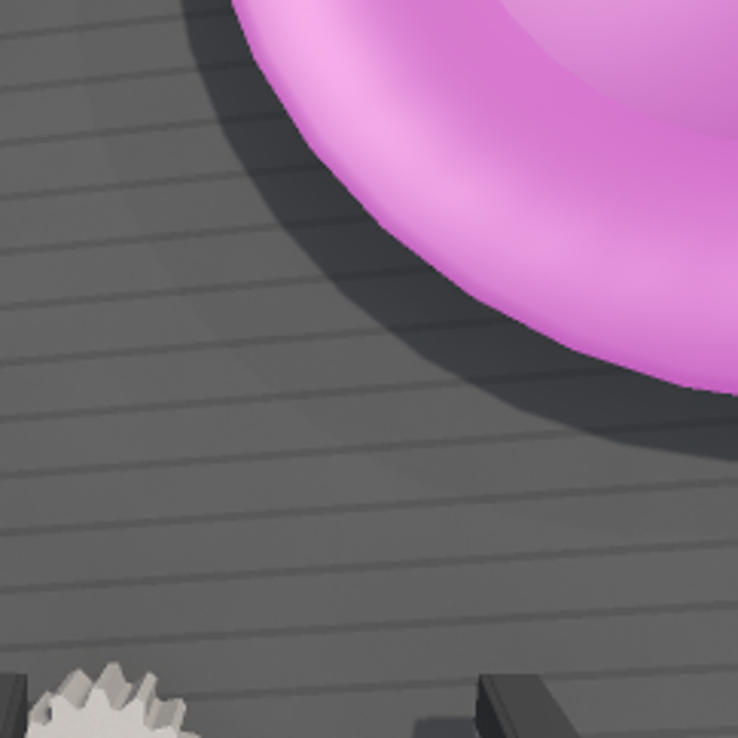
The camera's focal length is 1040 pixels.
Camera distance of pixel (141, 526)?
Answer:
That's 7.5 inches.
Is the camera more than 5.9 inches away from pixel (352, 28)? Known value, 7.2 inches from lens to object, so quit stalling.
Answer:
Yes
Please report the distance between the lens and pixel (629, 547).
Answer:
It's 7.8 inches away.
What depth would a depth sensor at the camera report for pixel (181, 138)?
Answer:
Depth: 7.6 inches.
